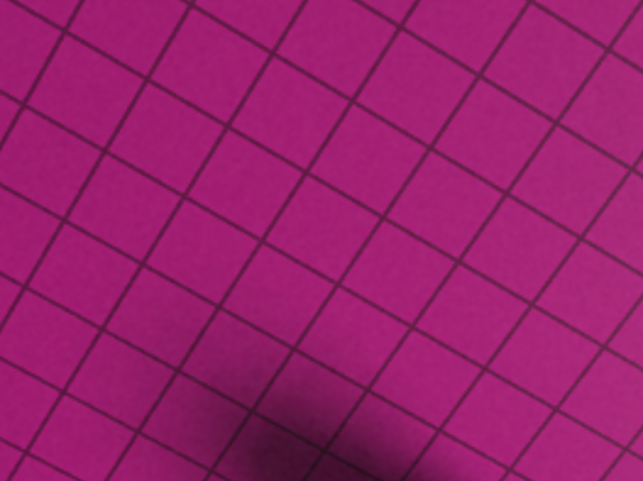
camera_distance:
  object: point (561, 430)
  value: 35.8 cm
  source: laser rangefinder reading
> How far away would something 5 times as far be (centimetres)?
That comes to 179 cm.
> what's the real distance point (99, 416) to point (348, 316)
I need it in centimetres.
Straight line: 6.5 cm.
